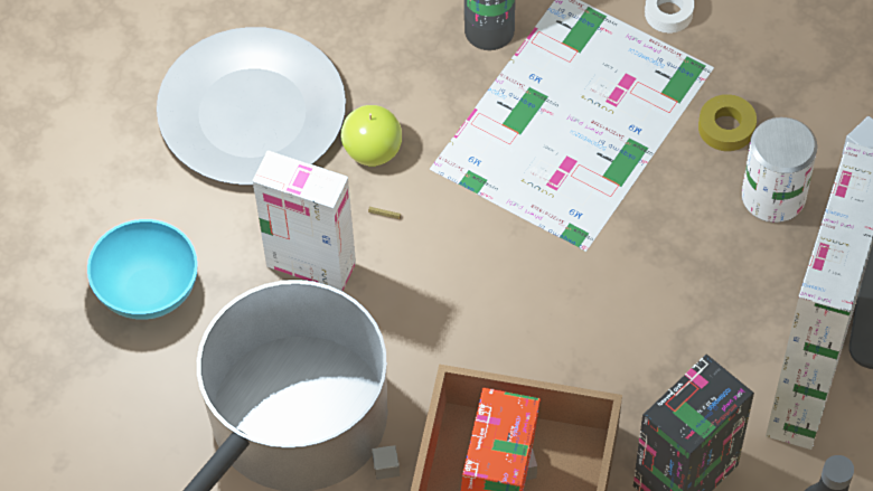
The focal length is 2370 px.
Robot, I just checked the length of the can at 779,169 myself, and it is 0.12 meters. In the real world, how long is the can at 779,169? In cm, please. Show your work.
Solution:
Real size ≈ 12.0 cm (your figure)
No estimate is needed, so the answer is 12.0 cm.
